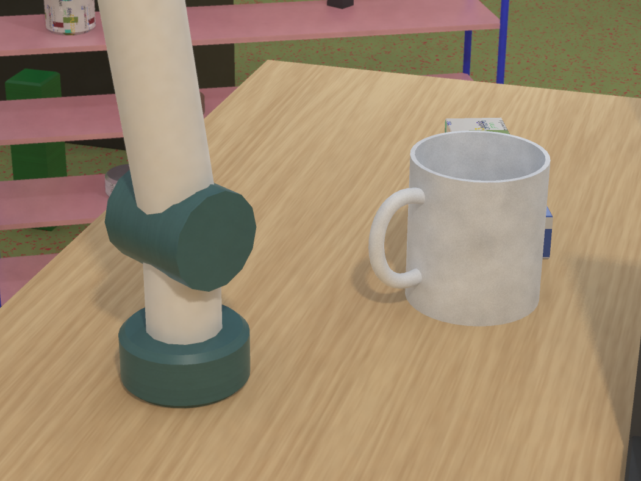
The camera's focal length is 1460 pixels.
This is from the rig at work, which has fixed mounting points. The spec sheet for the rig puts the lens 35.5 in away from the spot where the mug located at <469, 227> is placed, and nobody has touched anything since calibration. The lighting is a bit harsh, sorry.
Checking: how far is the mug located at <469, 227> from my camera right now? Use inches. 35.5 in
